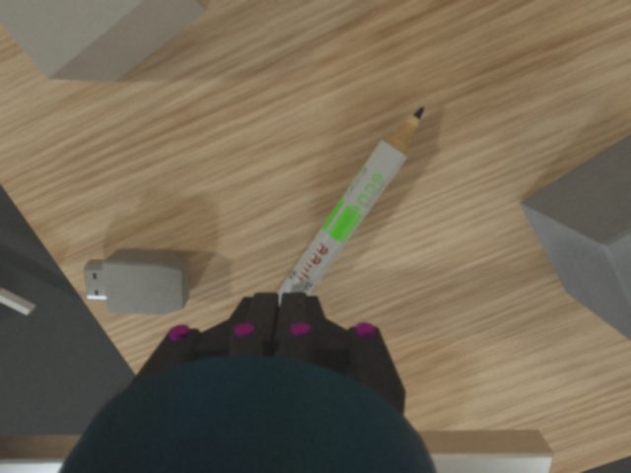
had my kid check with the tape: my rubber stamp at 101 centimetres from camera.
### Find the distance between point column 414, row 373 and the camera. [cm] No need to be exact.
15 centimetres, roughly.

